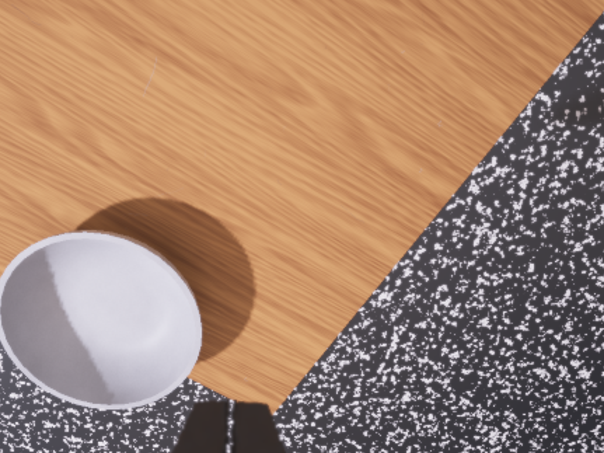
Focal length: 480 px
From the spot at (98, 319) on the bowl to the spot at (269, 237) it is 0.102 metres.
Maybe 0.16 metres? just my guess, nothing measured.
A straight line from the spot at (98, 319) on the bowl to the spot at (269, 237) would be 0.102 metres long.
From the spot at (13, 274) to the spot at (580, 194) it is 0.271 metres.
